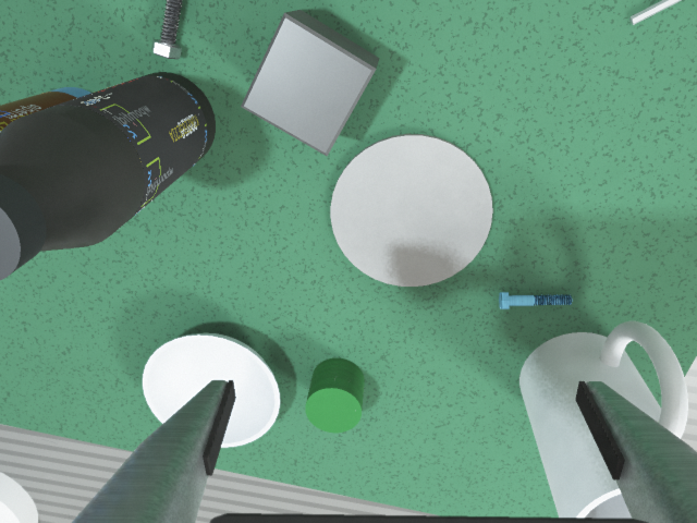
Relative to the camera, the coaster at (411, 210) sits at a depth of 30.5 centimetres.
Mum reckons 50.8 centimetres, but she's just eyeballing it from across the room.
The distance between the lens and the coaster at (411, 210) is 30.5 centimetres.
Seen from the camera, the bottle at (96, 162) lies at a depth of 18.9 centimetres.
